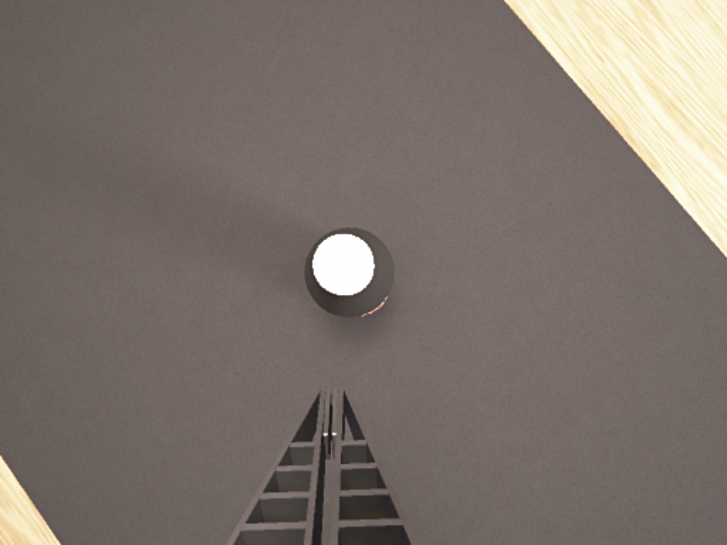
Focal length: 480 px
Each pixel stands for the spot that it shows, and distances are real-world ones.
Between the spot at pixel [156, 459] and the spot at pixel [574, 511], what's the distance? 33.2 cm
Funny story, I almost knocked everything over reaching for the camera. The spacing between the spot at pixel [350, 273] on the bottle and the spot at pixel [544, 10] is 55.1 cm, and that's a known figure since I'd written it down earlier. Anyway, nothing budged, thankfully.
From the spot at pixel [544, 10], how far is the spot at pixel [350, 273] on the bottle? 55.1 cm
